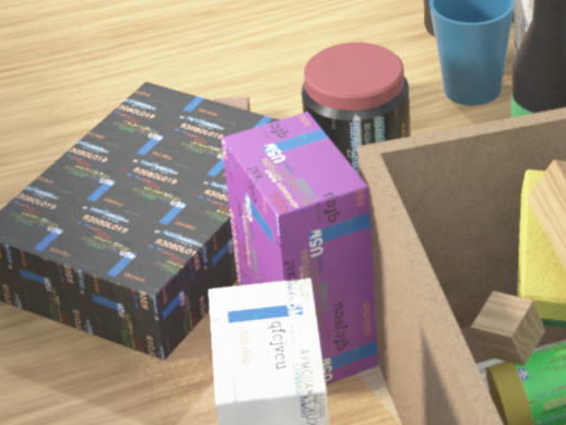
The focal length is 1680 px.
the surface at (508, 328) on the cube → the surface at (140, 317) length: 306 millimeters
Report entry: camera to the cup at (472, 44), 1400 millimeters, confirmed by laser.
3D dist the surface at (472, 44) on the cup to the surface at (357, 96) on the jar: 148 millimeters
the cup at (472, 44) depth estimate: 1400 millimeters
